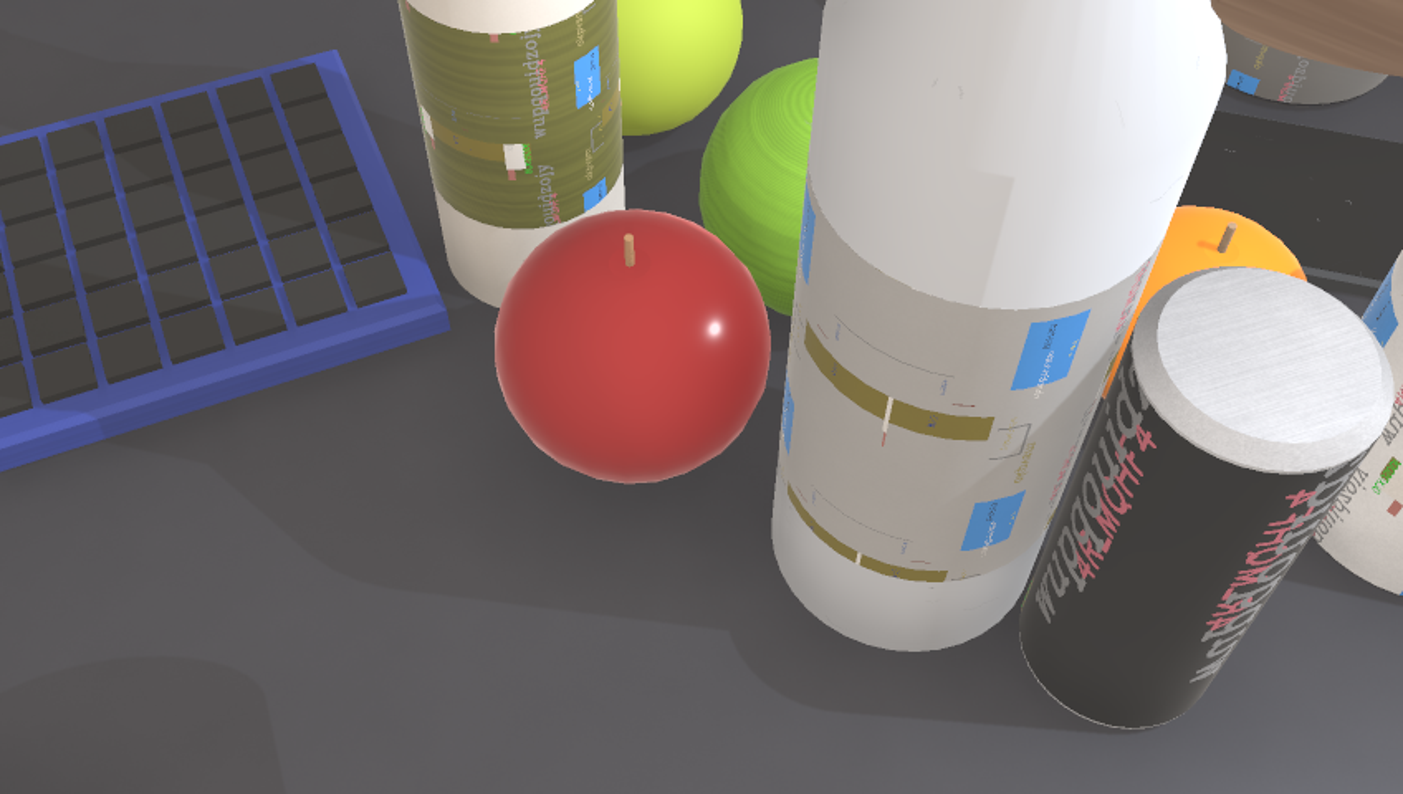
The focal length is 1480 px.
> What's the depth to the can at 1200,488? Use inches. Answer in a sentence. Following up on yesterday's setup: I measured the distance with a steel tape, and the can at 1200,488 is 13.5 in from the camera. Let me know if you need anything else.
The z-distance from the camera to the can at 1200,488 is 13.5 in.
